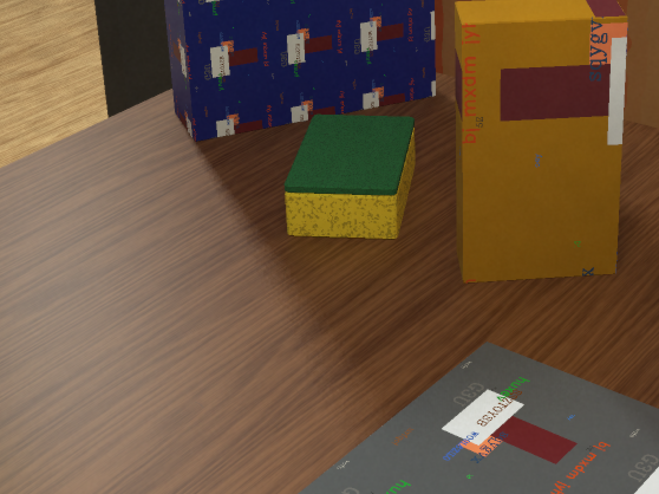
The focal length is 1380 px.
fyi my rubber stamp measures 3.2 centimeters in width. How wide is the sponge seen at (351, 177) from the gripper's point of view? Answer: In reality, the sponge seen at (351, 177) is 8.1 centimeters wide.
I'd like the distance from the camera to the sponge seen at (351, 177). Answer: The camera sees the sponge seen at (351, 177) at a depth of 89.9 centimeters.
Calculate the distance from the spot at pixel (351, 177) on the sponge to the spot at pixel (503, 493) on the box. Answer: Measured point to point, the spot at pixel (351, 177) on the sponge and the spot at pixel (503, 493) on the box are 30.4 centimeters apart.
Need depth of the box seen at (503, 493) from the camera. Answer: The scene depth at the box seen at (503, 493) is 64 centimeters.
